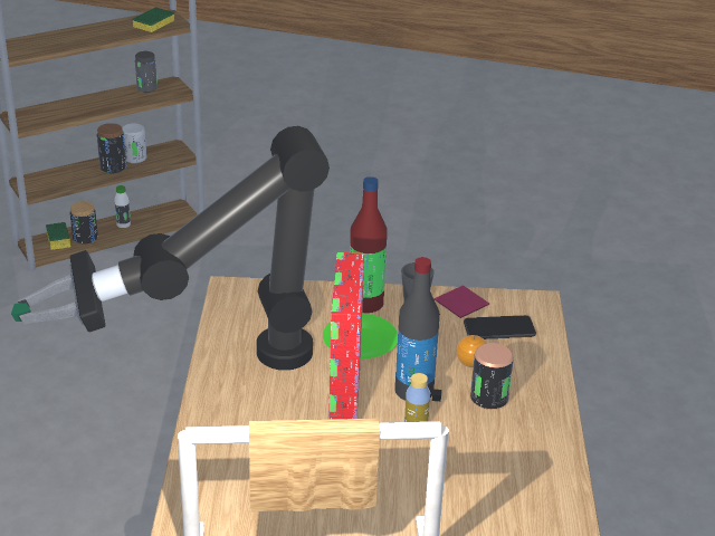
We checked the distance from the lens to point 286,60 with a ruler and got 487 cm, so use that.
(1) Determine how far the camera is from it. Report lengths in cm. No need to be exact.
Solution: 487 cm
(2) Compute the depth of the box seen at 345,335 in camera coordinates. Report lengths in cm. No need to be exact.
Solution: 205 cm
